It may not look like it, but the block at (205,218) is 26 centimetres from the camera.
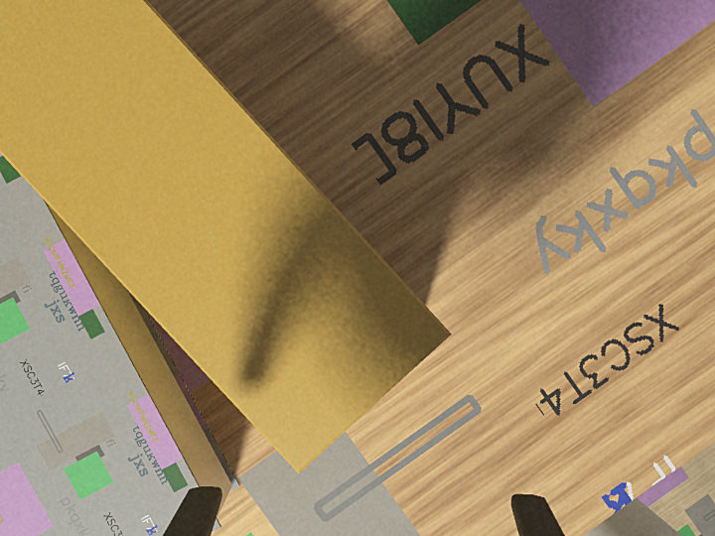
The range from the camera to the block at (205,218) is 26 centimetres.
